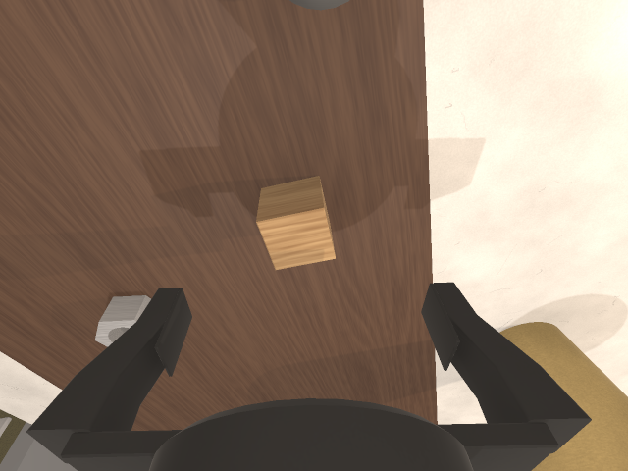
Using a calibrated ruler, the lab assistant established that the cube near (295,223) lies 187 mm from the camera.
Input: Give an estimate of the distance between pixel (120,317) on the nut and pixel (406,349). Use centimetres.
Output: 28.9 centimetres
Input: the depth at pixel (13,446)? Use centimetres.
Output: 198.7 centimetres
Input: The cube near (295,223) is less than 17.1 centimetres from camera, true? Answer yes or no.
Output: no
